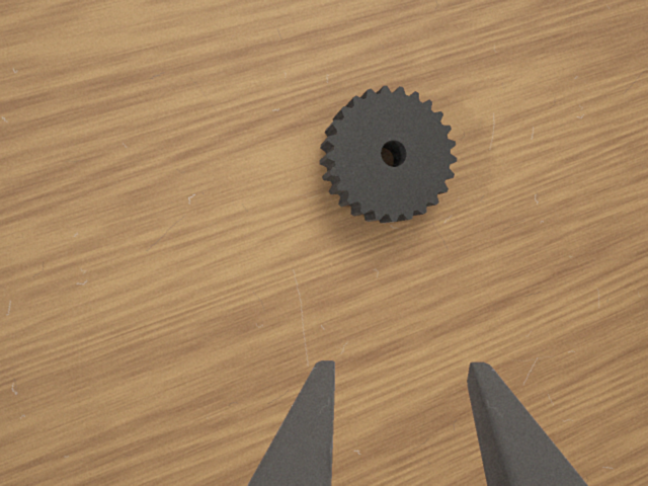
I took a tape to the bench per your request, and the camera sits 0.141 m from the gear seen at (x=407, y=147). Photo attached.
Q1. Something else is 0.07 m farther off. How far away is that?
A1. 0.211 m.

